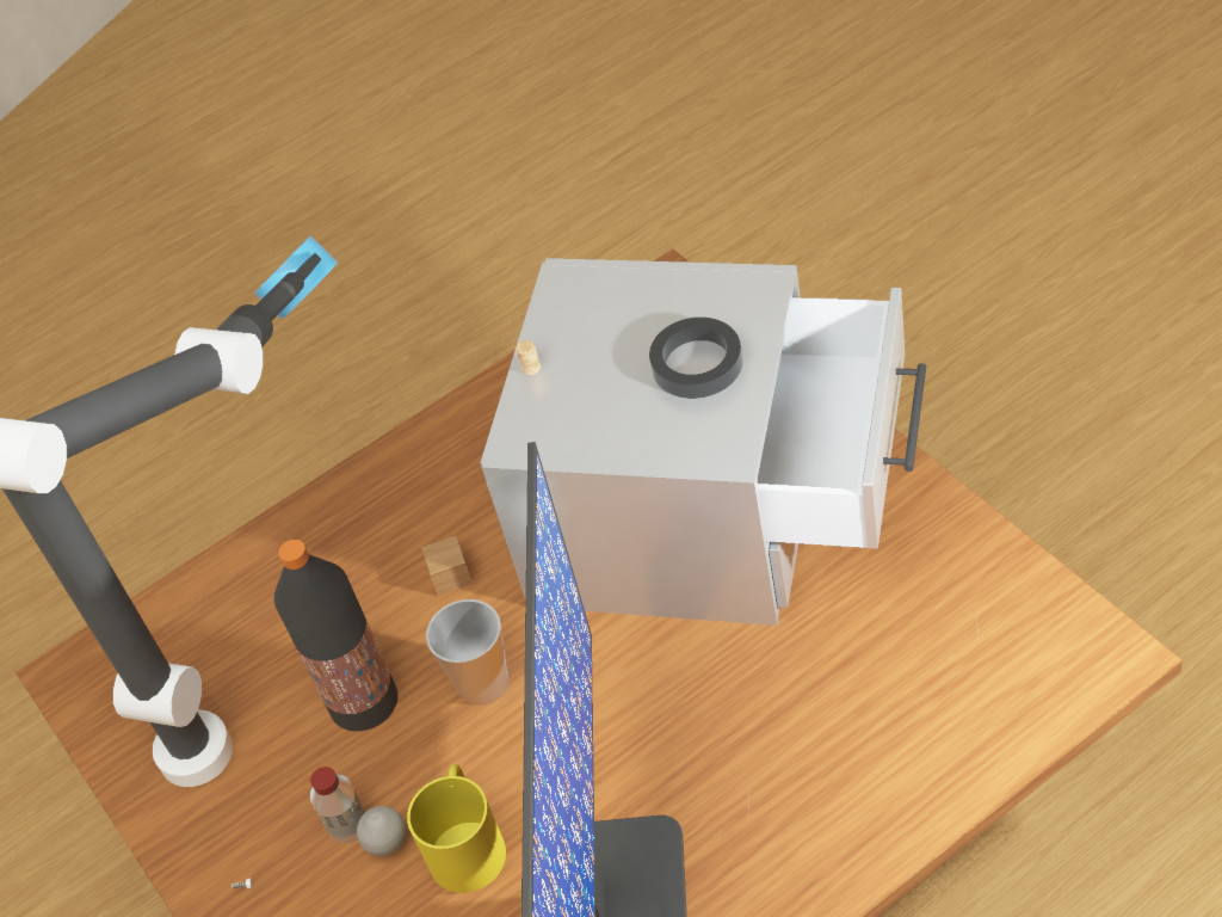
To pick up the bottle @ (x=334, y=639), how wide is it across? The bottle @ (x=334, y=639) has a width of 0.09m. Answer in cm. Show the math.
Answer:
Physical size ≈ 9.0 cm (given)
There's nothing to calculate: the width is 9.0 cm.
